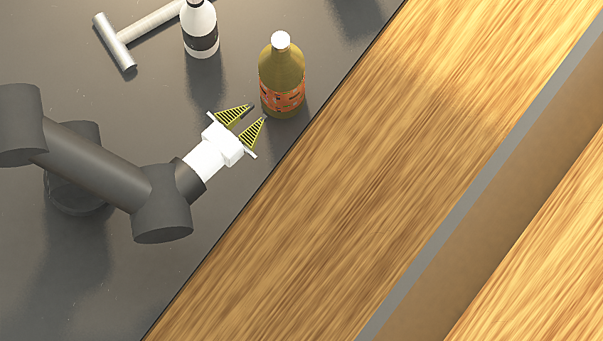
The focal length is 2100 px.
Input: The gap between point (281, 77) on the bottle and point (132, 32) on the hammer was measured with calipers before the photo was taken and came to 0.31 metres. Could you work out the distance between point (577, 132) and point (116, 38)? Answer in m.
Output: About 0.79 metres.
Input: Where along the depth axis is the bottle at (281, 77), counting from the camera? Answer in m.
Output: About 3.04 metres.
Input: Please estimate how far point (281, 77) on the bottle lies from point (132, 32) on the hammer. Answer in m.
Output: 0.31 metres.
